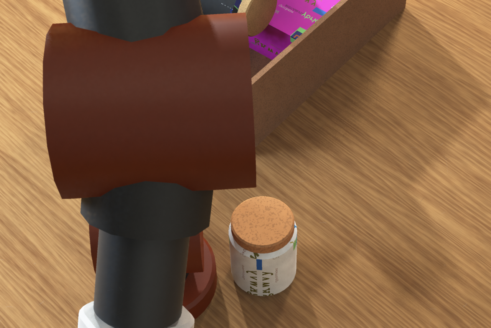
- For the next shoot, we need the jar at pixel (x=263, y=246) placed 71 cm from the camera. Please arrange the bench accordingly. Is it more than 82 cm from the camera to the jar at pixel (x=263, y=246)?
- yes
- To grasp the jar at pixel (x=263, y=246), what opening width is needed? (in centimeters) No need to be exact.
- 8 cm
